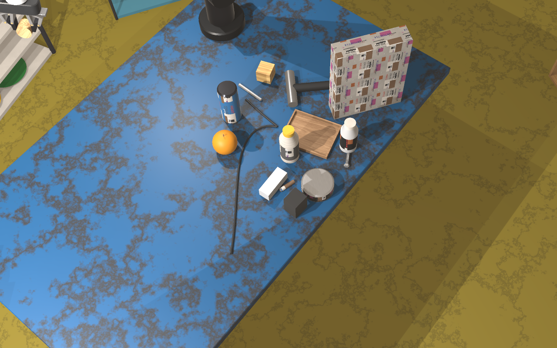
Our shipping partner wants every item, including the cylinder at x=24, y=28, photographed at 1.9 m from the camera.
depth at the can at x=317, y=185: 1.73 m
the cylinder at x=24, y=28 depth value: 1.55 m
